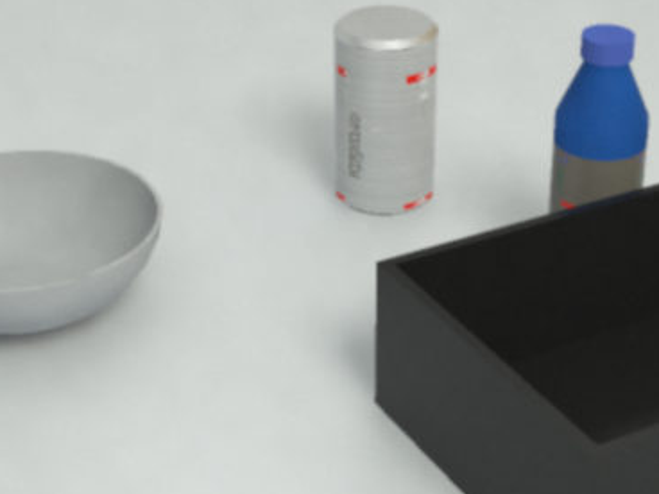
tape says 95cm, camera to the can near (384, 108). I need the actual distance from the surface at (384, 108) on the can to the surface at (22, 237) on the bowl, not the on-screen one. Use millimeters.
Roughly 205 millimeters

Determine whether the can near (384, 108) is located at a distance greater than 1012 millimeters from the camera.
No

